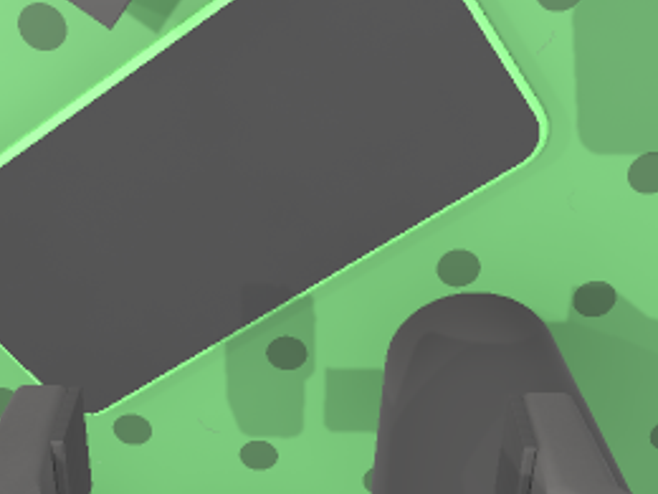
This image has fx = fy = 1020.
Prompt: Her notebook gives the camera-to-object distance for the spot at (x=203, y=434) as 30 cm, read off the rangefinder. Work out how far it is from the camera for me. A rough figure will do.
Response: 30 cm from the camera.

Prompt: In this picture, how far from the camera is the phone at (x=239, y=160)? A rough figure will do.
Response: The camera is 25 cm from the phone at (x=239, y=160).

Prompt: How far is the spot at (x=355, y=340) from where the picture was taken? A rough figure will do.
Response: 28 cm.

